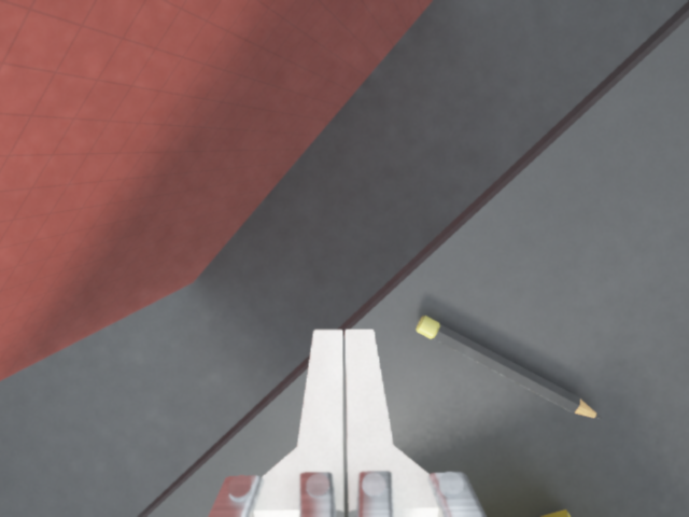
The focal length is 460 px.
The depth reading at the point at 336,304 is 1242 millimetres.
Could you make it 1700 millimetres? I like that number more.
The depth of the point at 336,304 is 1242 millimetres.
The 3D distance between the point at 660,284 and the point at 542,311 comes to 50 millimetres.
